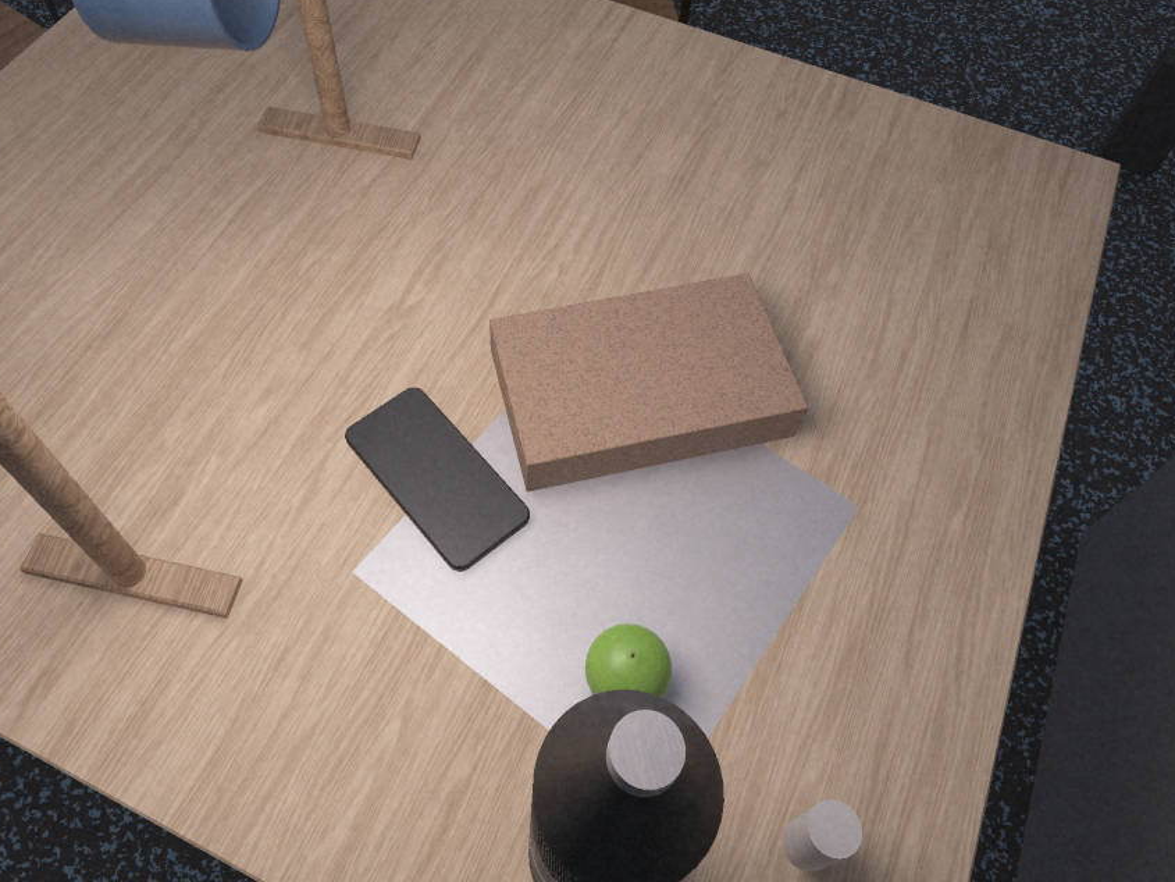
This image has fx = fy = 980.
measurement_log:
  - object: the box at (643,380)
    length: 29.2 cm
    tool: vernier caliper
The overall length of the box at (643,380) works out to 29.2 cm.
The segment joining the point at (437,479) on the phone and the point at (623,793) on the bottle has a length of 51.9 cm.
